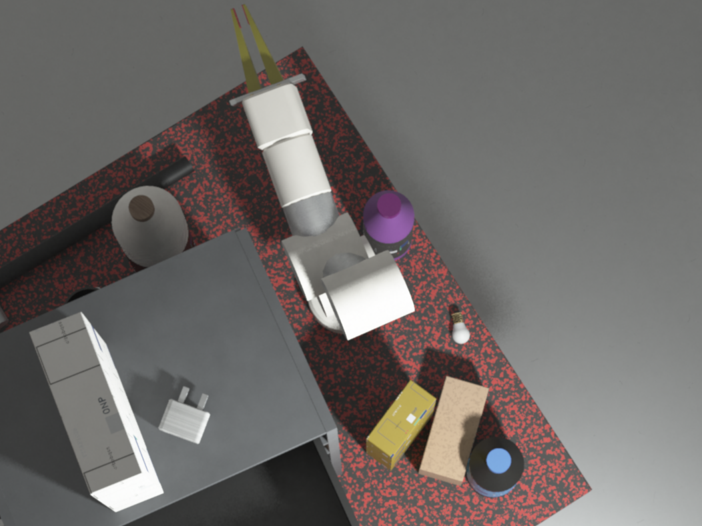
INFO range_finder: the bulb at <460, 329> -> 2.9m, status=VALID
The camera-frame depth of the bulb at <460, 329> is 2.9m.
